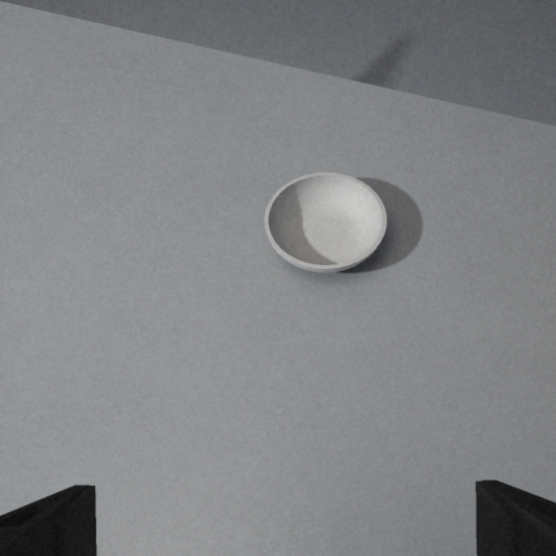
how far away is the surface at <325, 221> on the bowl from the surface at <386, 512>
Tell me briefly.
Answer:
My estimate is 20.4 cm.
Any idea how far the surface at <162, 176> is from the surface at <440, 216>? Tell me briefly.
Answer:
It comes to 22.6 cm.
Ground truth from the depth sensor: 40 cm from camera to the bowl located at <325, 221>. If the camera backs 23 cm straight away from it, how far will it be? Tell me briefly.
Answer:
That comes to 63 cm.
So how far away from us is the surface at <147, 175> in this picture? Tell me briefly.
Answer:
The depth is 44.3 cm.
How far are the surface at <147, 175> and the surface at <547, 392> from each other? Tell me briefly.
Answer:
33.8 cm
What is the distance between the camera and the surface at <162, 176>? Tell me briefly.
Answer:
Depth: 44.2 cm.
